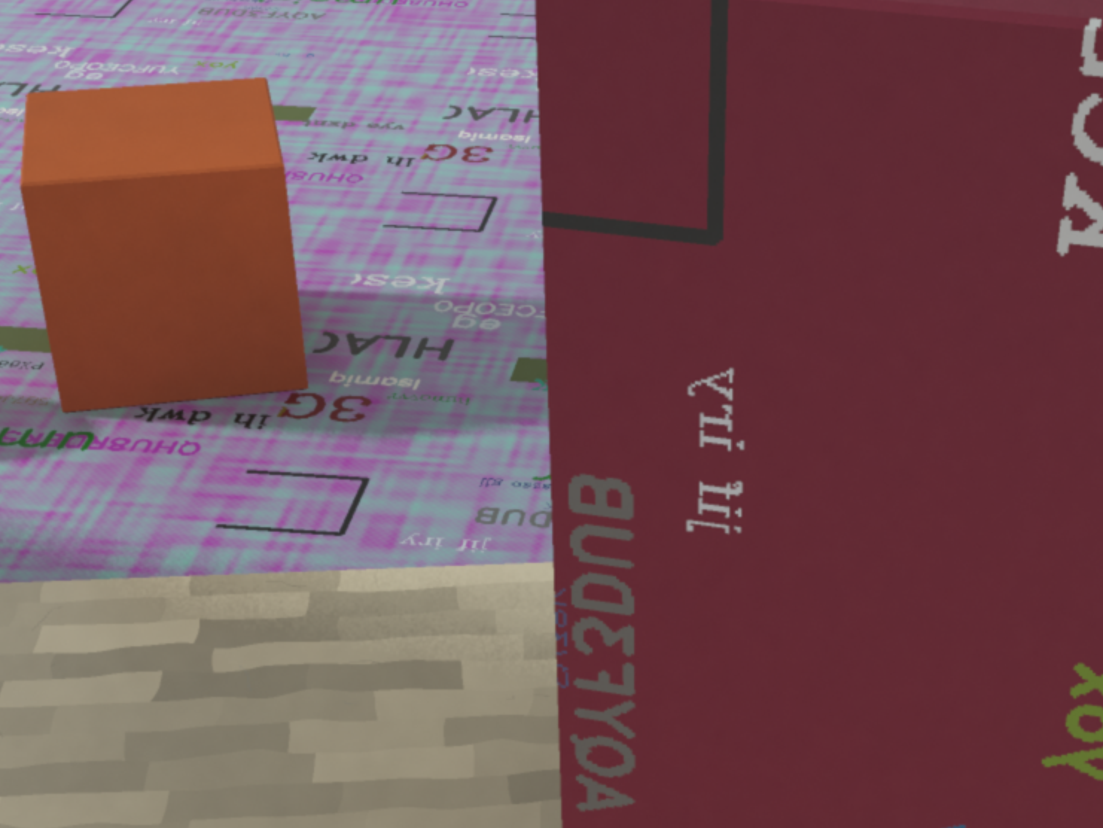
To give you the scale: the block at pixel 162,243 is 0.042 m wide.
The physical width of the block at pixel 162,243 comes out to 0.042 m.
